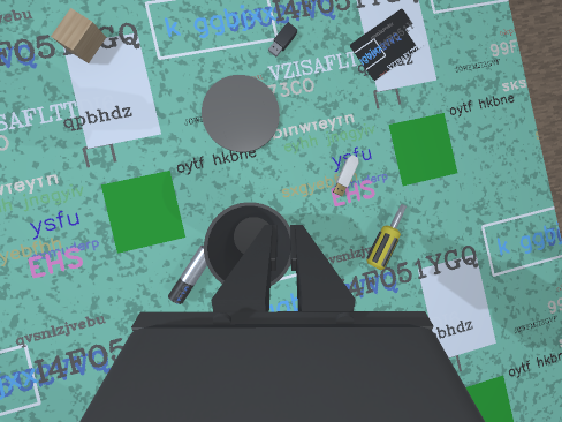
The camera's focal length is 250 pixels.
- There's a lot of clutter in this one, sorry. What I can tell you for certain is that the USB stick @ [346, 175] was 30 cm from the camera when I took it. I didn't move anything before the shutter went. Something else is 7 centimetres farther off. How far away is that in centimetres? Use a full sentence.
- It works out to 37 centimetres.
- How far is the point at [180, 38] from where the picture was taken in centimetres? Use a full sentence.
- The scene depth at the point at [180, 38] is 29.6 centimetres.
